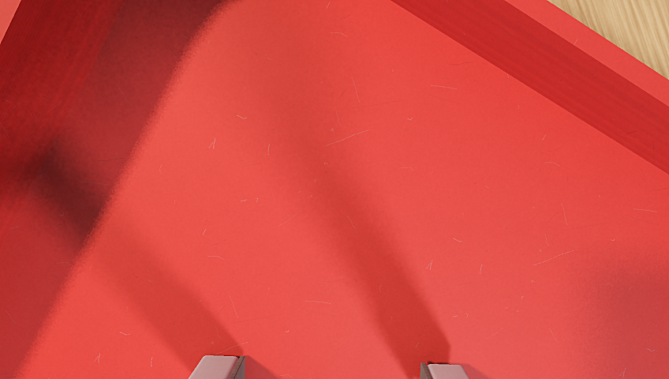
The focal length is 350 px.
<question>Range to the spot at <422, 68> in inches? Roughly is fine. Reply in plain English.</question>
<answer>The scene depth at the spot at <422, 68> is 4 inches.</answer>
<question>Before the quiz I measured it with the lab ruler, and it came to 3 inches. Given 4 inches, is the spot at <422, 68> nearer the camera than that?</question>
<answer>yep</answer>
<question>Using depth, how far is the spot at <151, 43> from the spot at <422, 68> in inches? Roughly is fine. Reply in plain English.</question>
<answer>In the real scene, the spot at <151, 43> and the spot at <422, 68> are separated by 2 inches, point to point.</answer>
